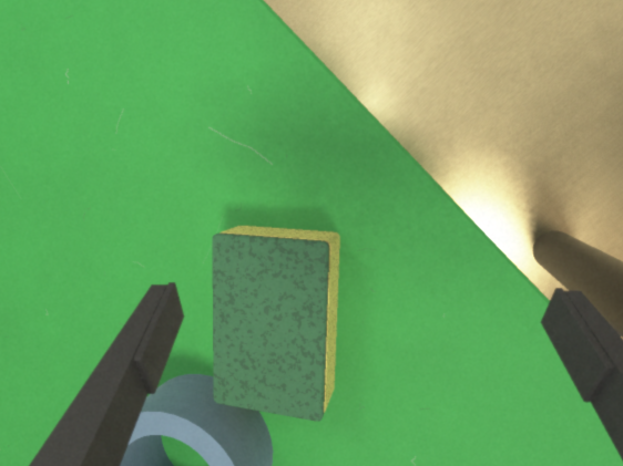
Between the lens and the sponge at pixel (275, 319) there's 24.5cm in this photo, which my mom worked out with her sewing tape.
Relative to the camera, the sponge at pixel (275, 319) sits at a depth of 24.5cm.
